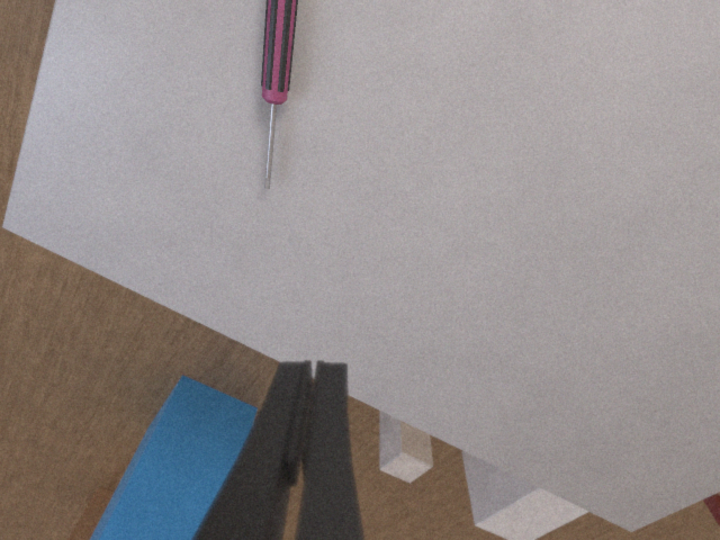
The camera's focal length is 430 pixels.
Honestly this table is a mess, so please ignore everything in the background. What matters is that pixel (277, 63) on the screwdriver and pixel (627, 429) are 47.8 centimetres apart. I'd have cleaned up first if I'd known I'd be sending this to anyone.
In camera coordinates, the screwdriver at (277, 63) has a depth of 25.5 centimetres.
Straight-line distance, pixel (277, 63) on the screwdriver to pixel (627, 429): 47.8 centimetres.
